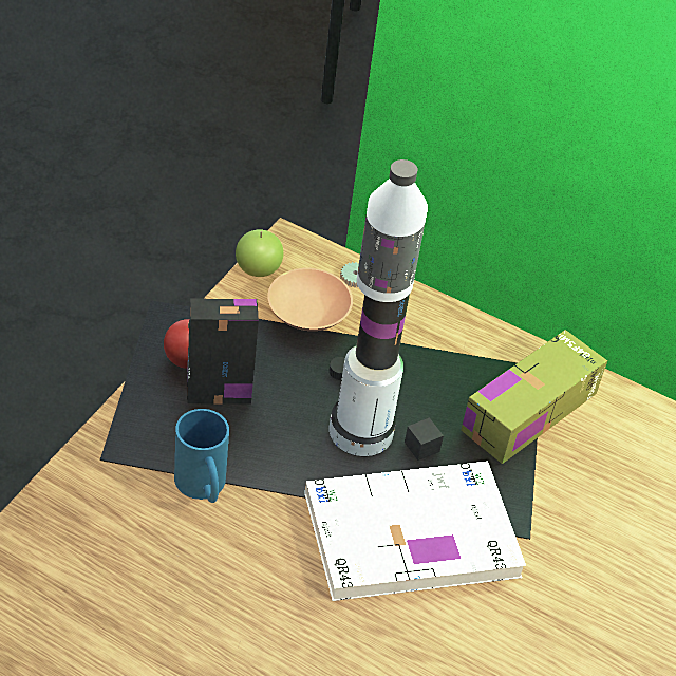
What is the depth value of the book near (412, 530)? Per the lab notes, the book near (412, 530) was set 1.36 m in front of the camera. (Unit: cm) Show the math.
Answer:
Depth = 136.0 cm, as given
There's nothing to calculate: the depth is 136.0 cm.
